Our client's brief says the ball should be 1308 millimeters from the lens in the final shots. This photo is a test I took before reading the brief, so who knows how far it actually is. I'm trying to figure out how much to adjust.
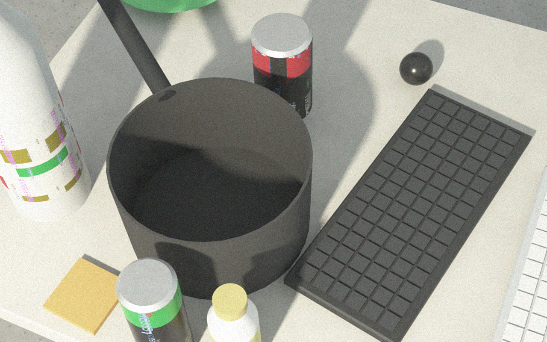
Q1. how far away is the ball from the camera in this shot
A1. 984 millimeters.

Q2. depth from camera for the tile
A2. 860 millimeters.

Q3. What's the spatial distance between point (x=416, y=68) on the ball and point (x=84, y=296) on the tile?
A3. 449 millimeters.

